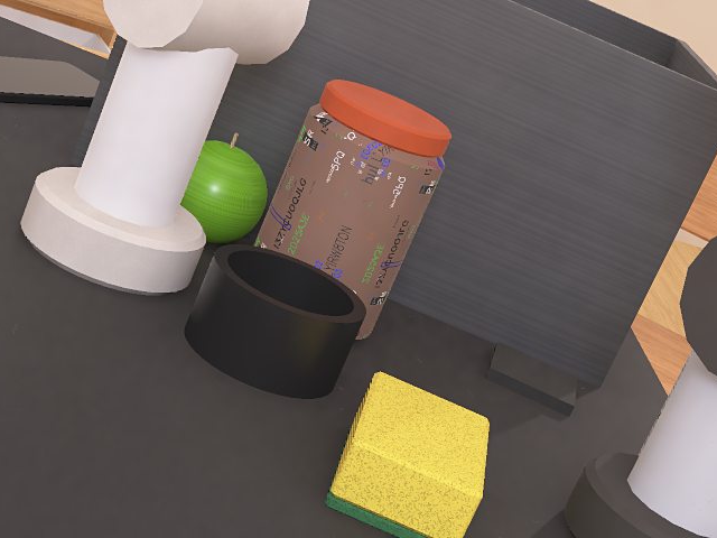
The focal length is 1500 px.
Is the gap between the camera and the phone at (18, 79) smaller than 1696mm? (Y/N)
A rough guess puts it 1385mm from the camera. Y
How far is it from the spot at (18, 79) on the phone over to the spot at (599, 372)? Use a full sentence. The direct distance between the spot at (18, 79) on the phone and the spot at (599, 372) works out to 491mm.
